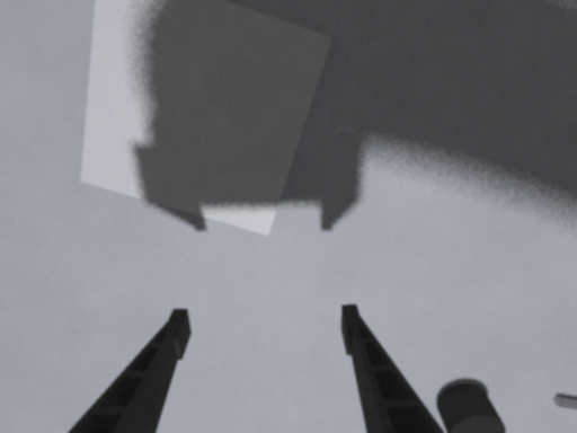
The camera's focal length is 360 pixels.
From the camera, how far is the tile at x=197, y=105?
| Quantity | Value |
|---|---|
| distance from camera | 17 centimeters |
That's 17 centimeters.

